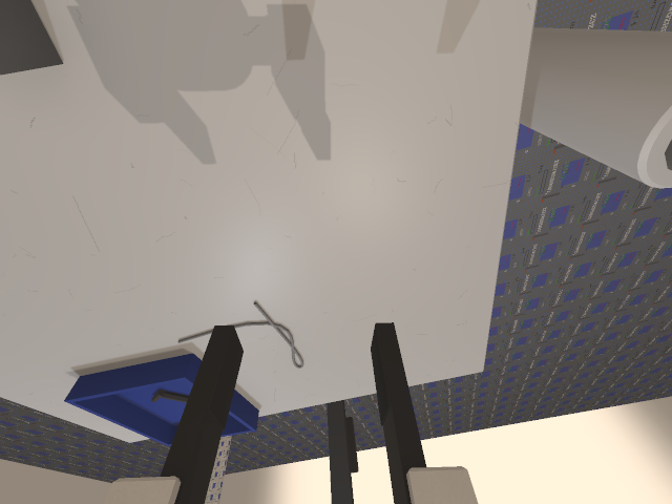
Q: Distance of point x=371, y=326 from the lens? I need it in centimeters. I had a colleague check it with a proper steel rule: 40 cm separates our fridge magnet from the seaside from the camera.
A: 32 cm
